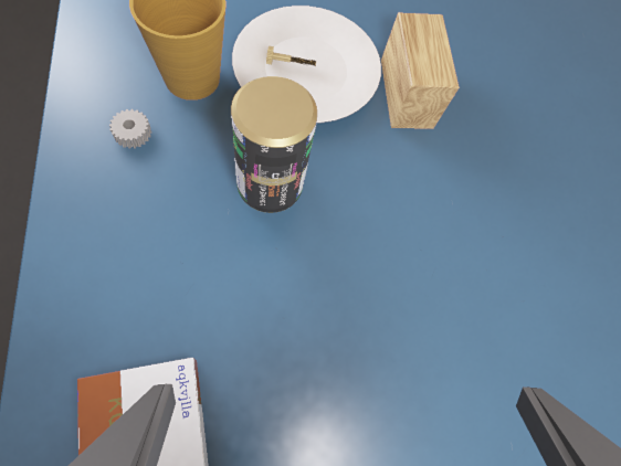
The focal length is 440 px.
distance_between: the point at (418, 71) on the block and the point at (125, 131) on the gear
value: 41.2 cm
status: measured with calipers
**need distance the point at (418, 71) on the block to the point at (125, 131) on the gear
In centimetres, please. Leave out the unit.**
41.2

